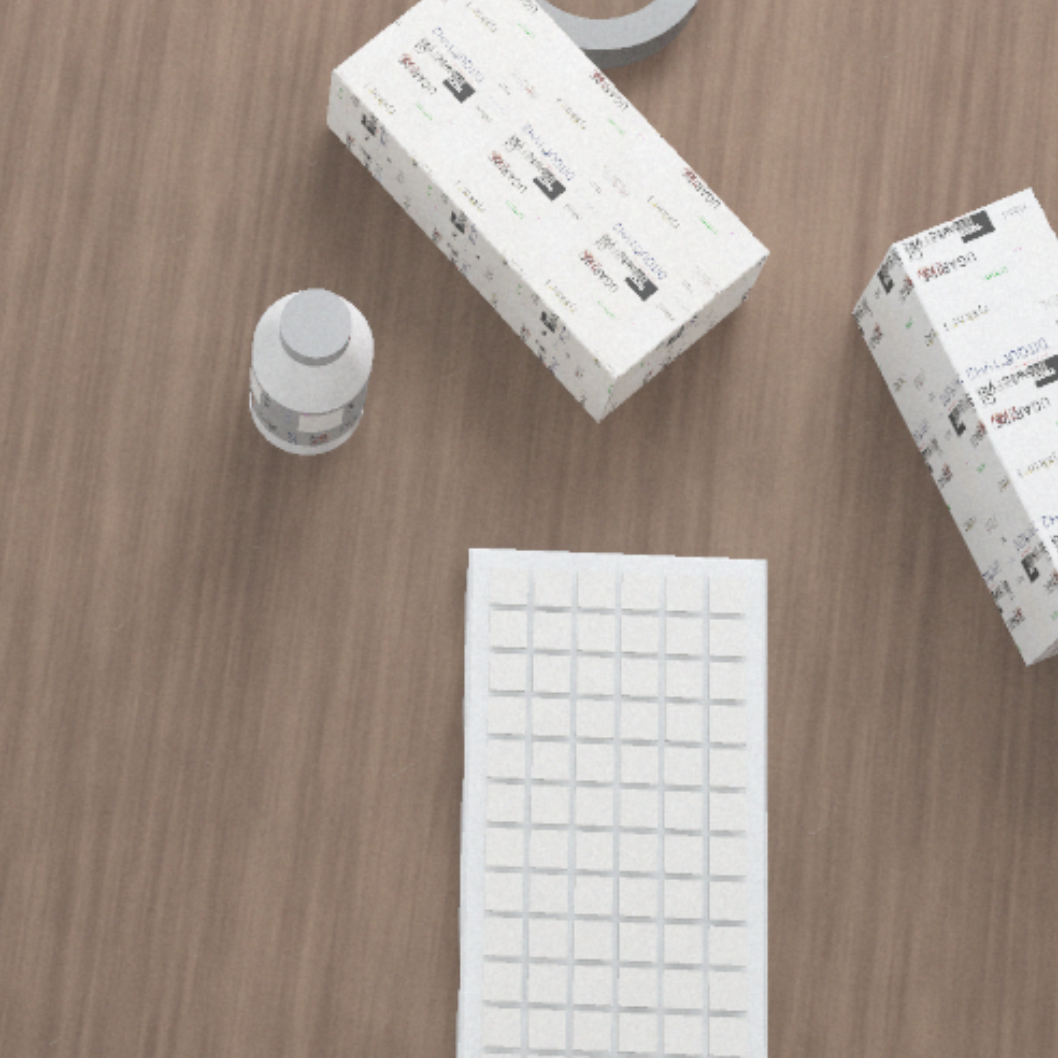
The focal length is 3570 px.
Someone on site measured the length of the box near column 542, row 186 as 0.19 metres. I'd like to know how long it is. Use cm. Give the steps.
Physical size ≈ 19.0 cm (given)
So the length is 19.0 cm.
